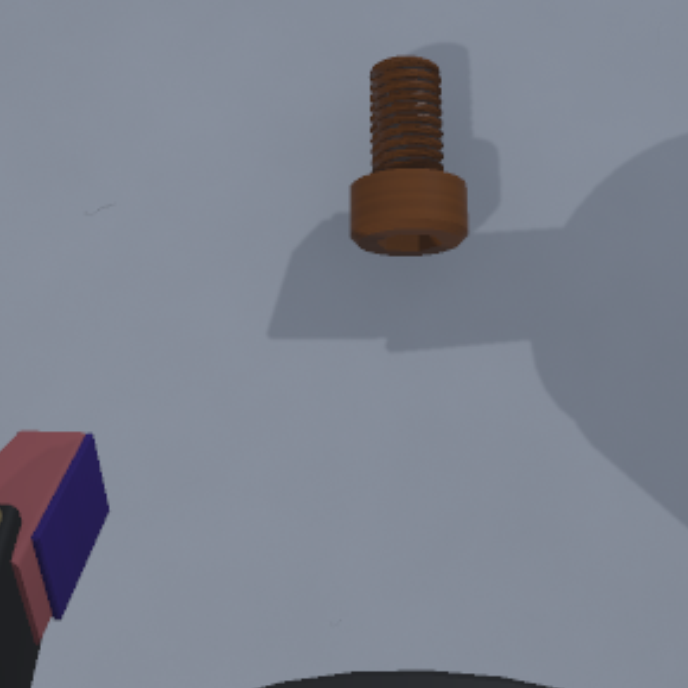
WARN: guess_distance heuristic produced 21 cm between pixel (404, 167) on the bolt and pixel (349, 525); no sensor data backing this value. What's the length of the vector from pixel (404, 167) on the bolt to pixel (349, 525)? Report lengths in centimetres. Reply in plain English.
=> The distance is about 9 cm.
